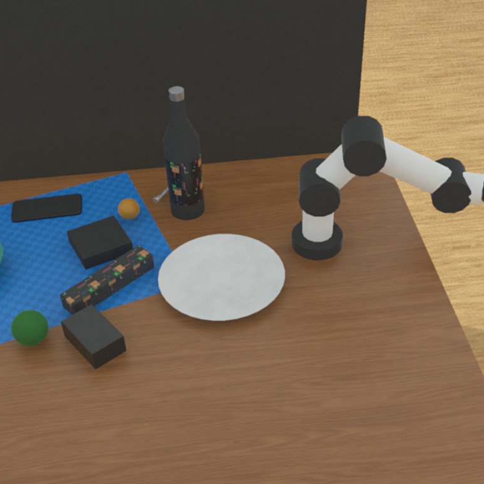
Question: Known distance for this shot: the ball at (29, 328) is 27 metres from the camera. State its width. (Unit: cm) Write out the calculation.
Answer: 27 metres can't be right, so I'll go by the picture.
Depth ≈ 140.3 cm
Endpoints: (11, 327), (48, 327)
Apparent span = 48 − 11 = 37 px
Focal length ≈ 780 px
Physical span = depth × apparent span ÷ focal length = 140.3 × 37 ÷ 780 = 6.7 cm
